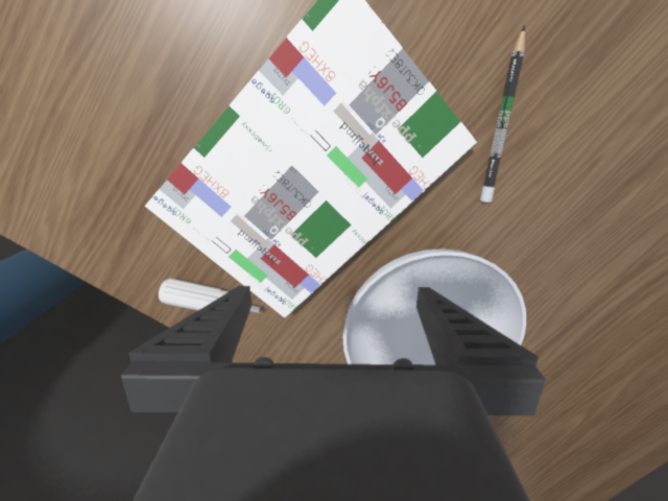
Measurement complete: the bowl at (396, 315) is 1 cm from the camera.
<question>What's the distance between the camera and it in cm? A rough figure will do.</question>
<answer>It looks closer to 38 cm, so I'd double-check that 1 cm.</answer>
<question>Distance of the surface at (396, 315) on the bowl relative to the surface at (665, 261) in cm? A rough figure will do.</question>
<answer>about 29 cm</answer>
